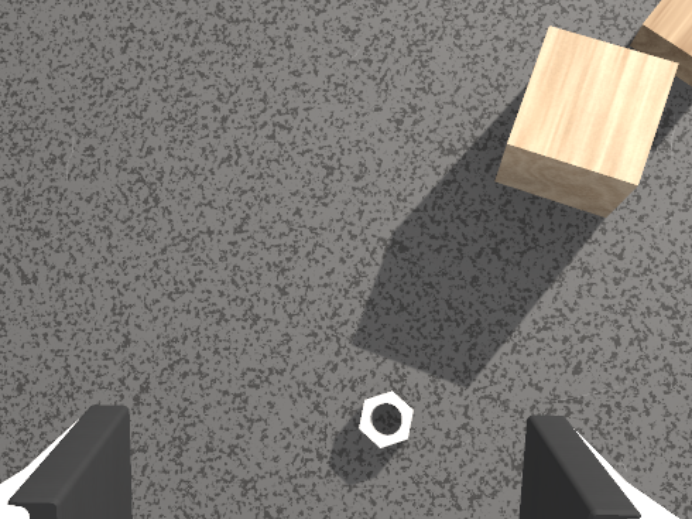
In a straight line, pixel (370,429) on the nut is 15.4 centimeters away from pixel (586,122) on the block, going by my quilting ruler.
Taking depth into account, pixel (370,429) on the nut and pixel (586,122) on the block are 15.4 centimeters apart.
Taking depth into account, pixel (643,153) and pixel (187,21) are 22.7 centimeters apart.
